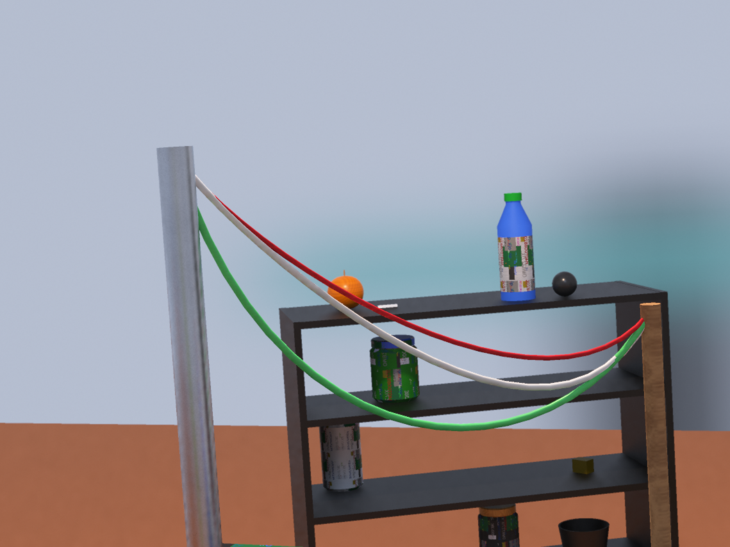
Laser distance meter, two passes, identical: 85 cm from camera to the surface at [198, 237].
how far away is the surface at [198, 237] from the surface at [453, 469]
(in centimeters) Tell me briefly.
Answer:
It comes to 468.1 cm.
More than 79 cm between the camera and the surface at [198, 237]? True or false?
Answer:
true
